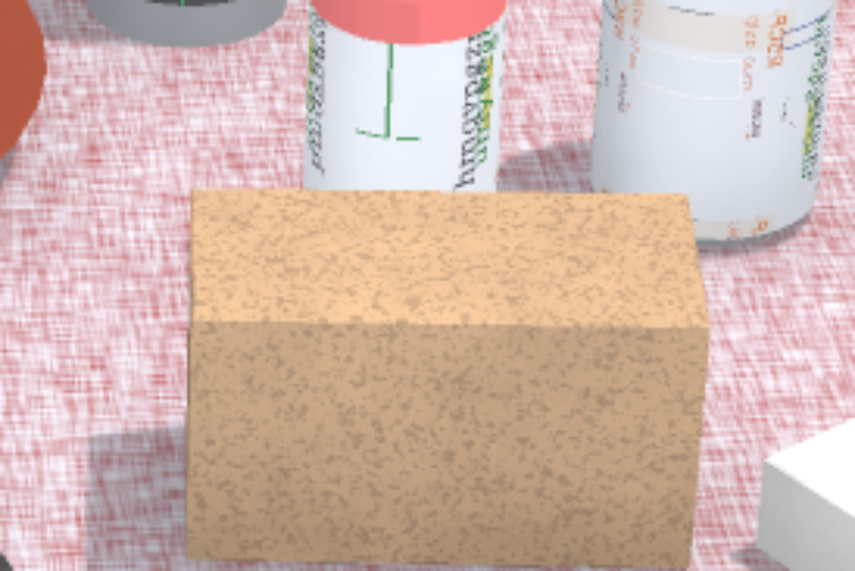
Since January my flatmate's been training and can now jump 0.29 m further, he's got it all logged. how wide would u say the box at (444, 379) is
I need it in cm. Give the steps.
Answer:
Distance ≈ 125.7 cm
Edge pixels: (187, 373), (702, 382)
Apparent span = √((702 − 187)² + (382 − 373)²) = 515 px
Focal length ≈ 4860 px
Physical span = distance × apparent span / focal length = 125.7 × 515 / 4860 = 13.3 cm
